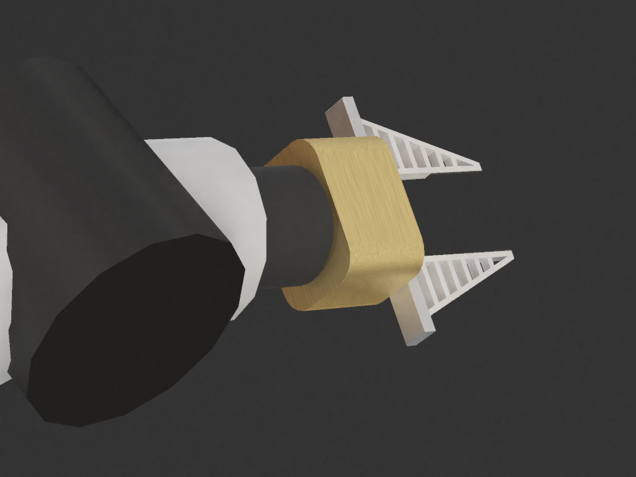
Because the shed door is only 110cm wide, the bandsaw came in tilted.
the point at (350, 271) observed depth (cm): 118.9
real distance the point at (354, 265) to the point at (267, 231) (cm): 4.2
